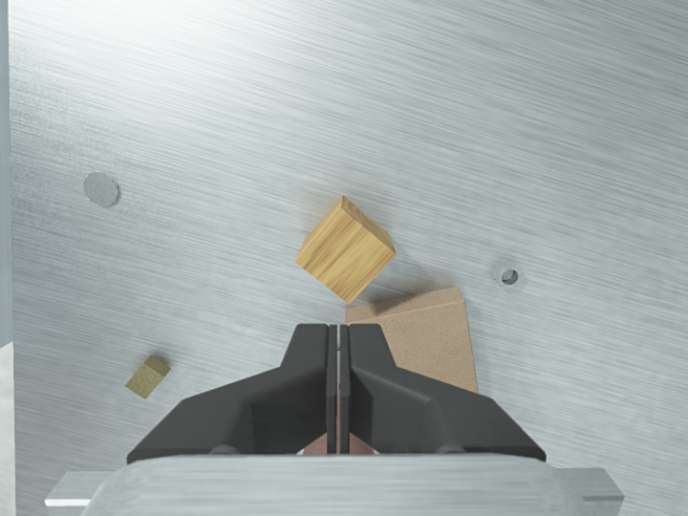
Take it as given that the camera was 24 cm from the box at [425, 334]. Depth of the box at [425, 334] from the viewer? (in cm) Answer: 24 cm
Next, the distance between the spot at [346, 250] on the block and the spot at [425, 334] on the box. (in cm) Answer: approx. 8 cm
